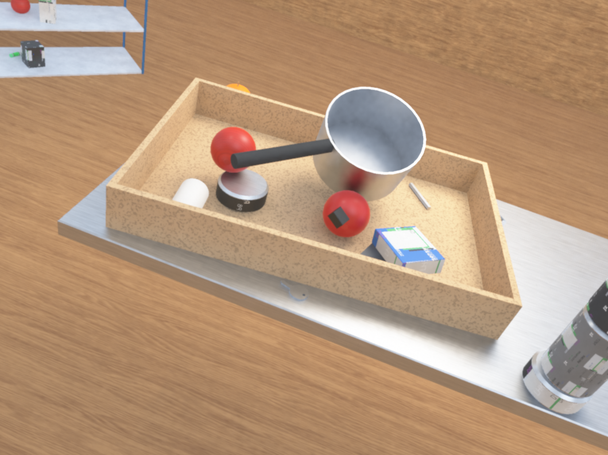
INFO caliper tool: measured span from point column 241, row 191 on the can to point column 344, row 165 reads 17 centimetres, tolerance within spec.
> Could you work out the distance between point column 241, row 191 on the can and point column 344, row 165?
Taking depth into account, point column 241, row 191 on the can and point column 344, row 165 are 17 centimetres apart.
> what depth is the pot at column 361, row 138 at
The pot at column 361, row 138 has a depth from the camera of 96.3 centimetres.
